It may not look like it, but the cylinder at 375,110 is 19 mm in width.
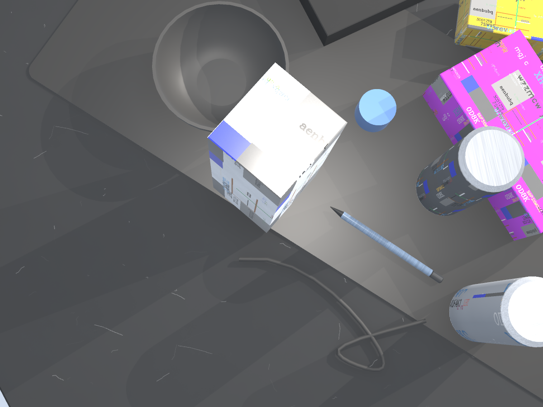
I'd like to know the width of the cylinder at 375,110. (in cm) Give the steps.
True size ≈ 1.9 cm (your figure)
So the width is 1.9 cm.
